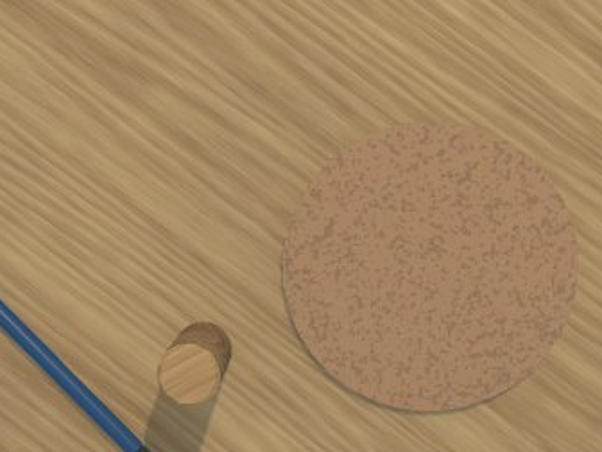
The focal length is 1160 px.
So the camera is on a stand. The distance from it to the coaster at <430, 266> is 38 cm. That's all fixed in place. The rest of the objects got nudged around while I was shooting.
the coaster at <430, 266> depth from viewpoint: 38 cm
